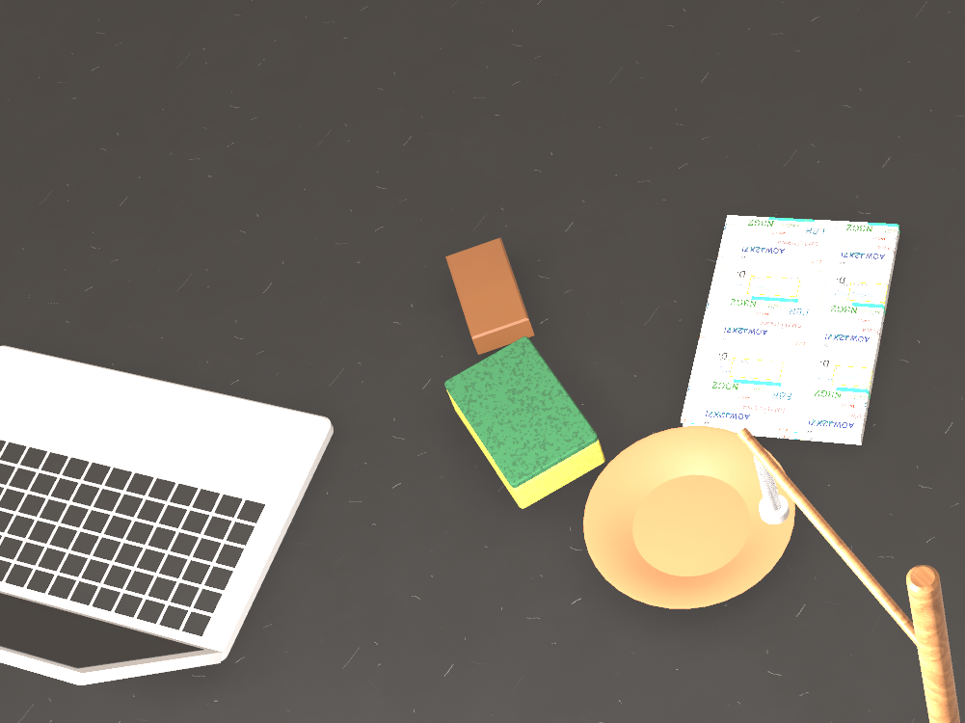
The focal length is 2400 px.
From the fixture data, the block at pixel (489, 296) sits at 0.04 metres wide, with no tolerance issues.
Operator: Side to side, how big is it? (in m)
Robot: 0.04
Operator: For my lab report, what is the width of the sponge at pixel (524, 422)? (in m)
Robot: 0.07
